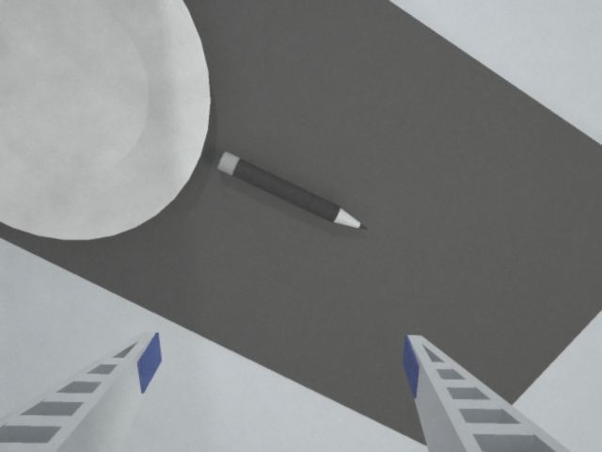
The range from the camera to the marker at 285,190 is 343 mm.
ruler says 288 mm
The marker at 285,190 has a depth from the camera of 288 mm.
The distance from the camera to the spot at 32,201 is 295 mm.
